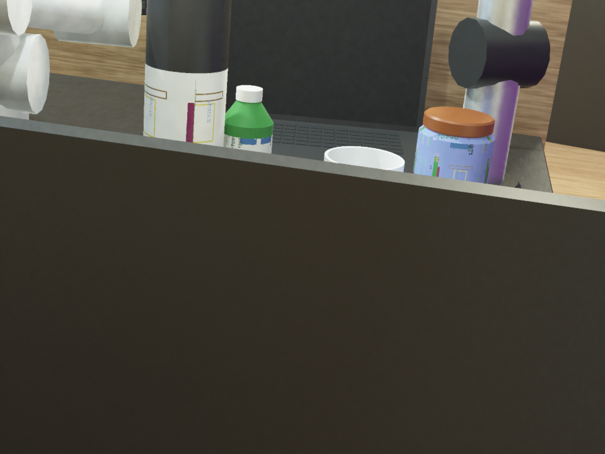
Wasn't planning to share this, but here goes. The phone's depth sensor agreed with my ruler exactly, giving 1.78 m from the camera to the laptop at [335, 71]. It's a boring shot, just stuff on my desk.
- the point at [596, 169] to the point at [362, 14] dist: 3.831 m
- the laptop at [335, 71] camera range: 1.78 m
